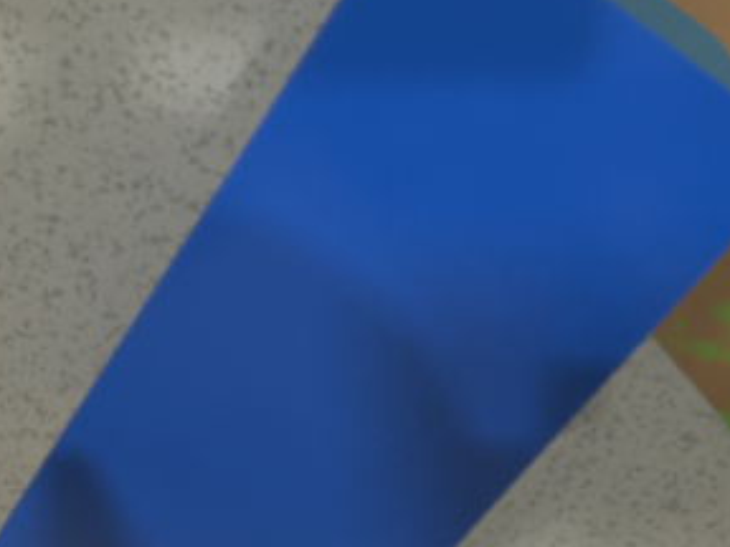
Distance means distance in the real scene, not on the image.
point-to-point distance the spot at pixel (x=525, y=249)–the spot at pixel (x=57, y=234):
9.2 cm
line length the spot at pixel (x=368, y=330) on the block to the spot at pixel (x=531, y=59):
3.3 cm
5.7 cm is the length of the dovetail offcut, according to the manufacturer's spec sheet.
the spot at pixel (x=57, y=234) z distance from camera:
16.1 cm
